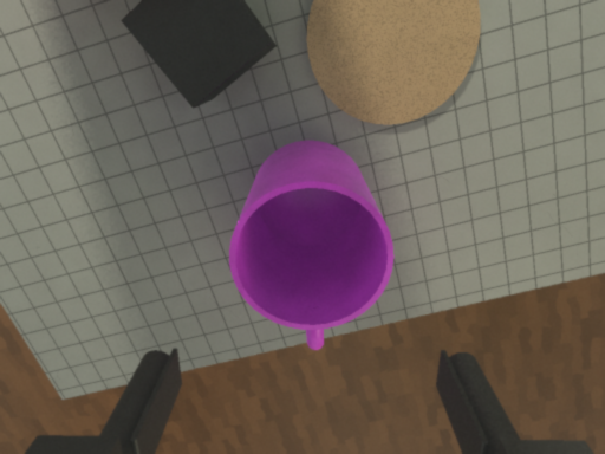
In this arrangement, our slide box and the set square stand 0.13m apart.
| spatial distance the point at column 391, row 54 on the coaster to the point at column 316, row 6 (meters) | 0.05 |
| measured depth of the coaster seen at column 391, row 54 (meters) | 0.26 |
